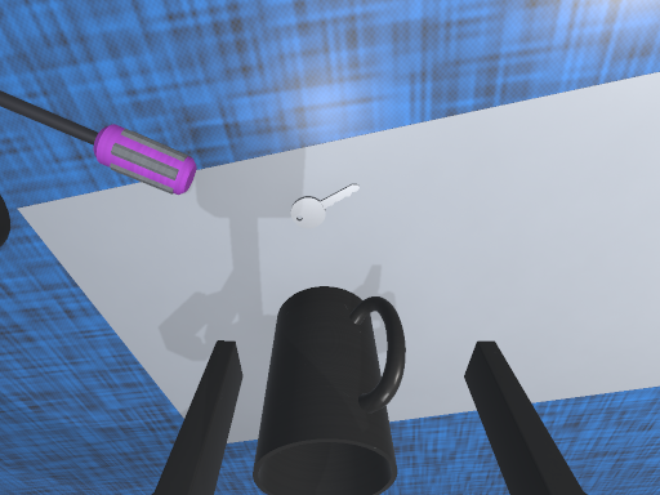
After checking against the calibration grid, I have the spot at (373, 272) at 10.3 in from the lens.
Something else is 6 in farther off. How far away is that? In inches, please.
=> 16.3
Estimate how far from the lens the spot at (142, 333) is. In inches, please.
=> 11.5
